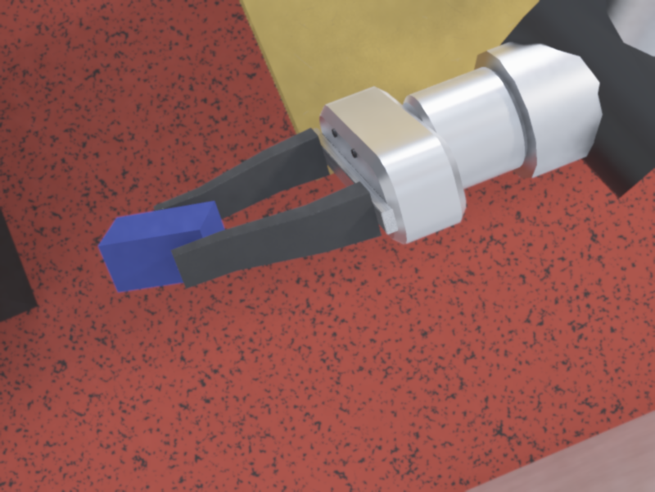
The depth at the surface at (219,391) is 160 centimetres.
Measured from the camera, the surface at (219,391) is 160 centimetres away.
